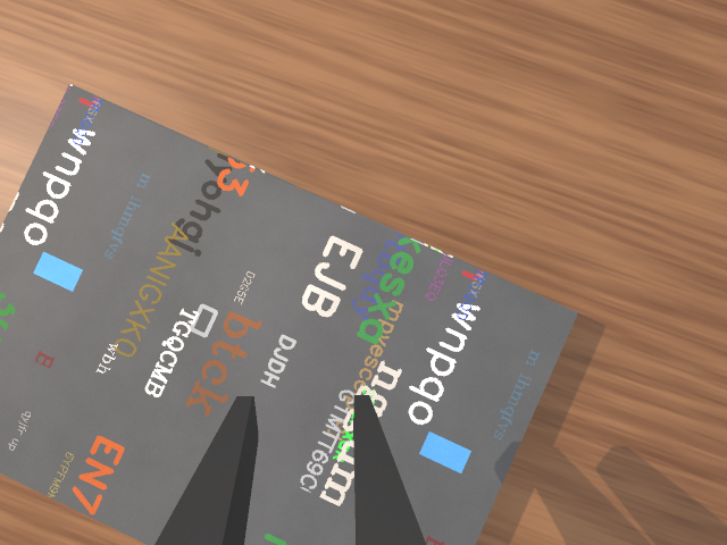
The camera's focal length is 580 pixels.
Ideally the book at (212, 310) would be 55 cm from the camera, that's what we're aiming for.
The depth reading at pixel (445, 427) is 25 cm.
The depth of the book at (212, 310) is 25.2 cm.
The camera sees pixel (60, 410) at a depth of 25 cm.
